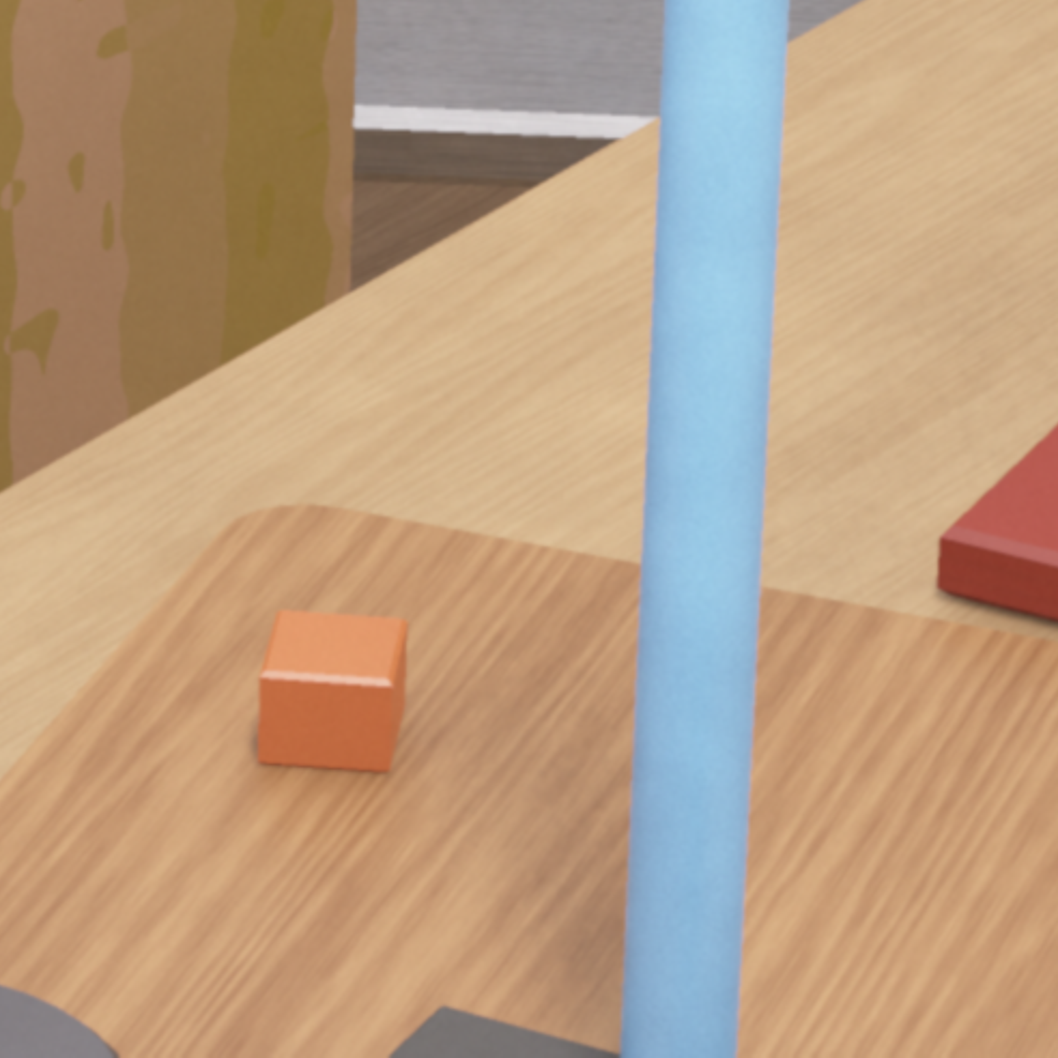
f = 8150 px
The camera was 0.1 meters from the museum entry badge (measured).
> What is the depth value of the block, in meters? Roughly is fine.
1.5 meters
